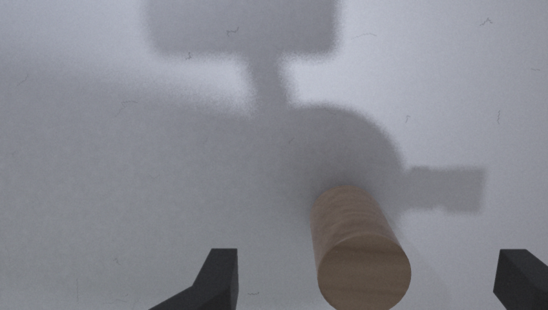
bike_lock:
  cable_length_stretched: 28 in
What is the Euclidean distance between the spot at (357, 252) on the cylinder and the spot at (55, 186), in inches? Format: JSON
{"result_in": 5.8}
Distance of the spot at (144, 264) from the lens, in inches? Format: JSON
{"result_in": 8.7}
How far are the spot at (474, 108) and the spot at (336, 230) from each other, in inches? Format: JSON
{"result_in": 3.5}
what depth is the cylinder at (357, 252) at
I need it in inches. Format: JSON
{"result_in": 6.2}
